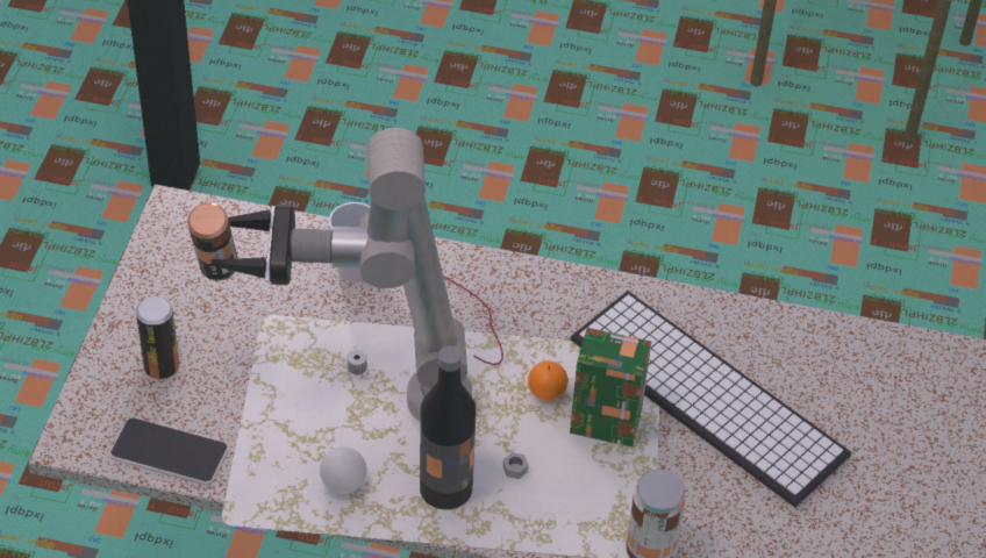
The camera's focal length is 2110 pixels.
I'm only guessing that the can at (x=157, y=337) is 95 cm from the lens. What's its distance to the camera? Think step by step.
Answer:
Physical span ≈ 5.3 cm
Edge pixels: (139, 340), (176, 335)
Span in the image = √((176 - 139)² + (340 - 335)²) = 37 px
Depth = focal length · physical span / span in the image = 2110 · 5.3 / 37 = 302.2 cm
